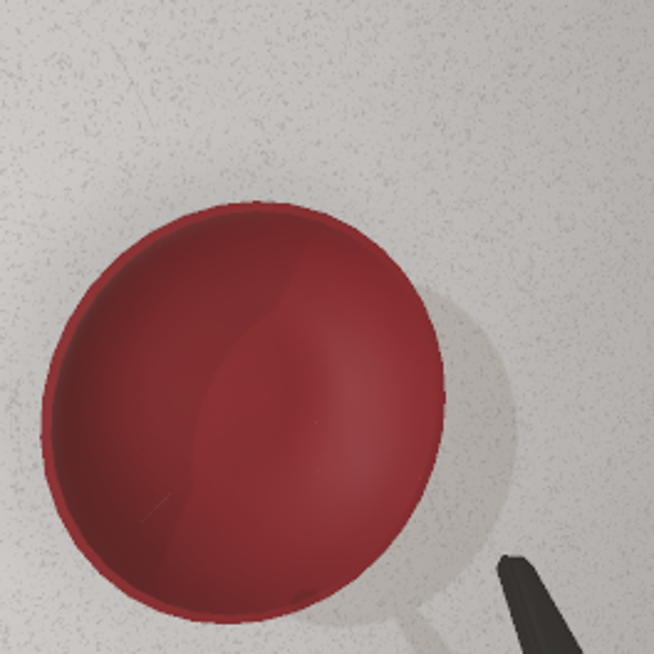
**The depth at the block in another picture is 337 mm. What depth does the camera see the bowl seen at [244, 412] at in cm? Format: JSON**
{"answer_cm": 24.8}

